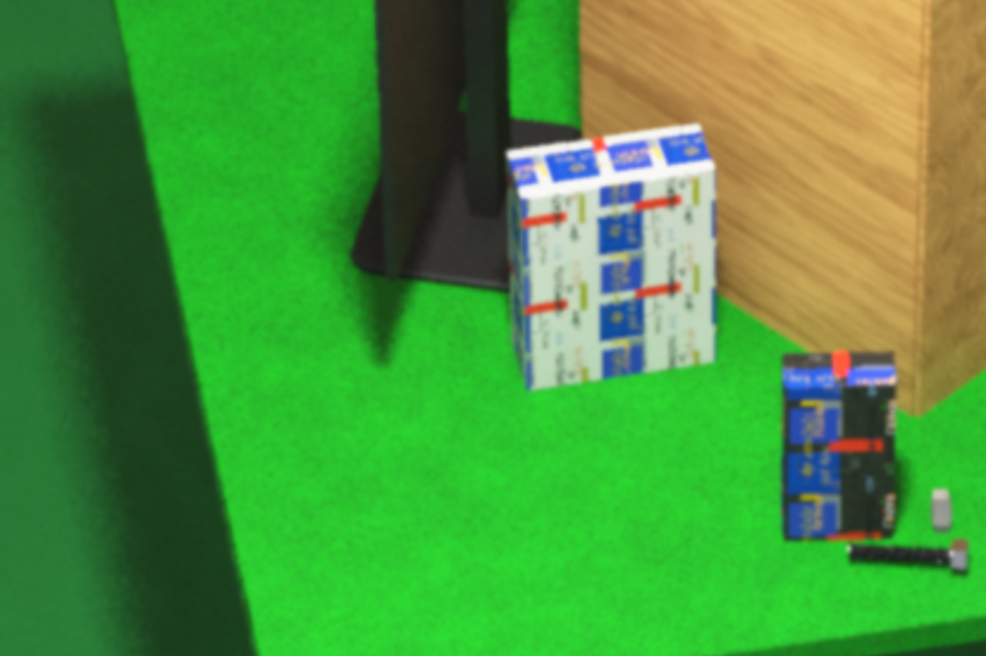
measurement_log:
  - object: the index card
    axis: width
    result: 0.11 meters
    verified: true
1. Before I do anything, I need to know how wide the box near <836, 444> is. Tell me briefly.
Around 0.09 meters, I'd say.
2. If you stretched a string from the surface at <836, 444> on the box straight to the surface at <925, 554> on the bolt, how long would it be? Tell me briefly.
The distance is about 0.12 meters.
